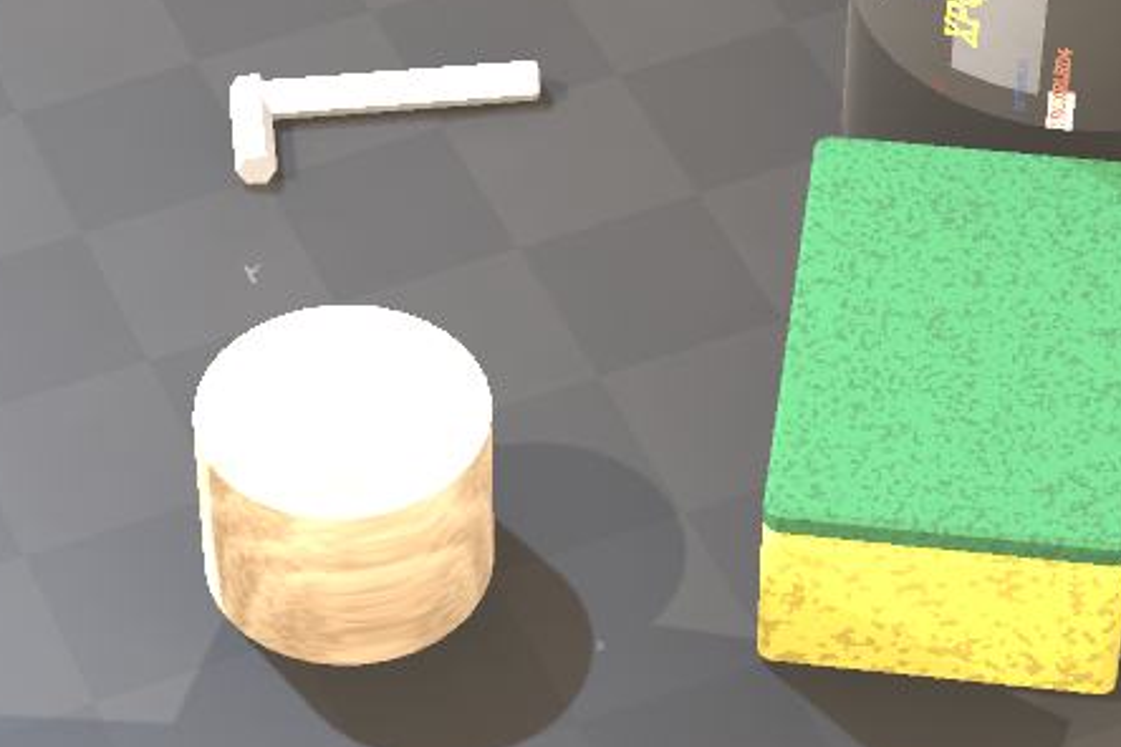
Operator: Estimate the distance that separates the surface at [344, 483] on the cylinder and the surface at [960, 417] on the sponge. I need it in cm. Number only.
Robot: 10.8
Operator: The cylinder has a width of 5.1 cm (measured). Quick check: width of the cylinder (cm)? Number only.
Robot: 5.1
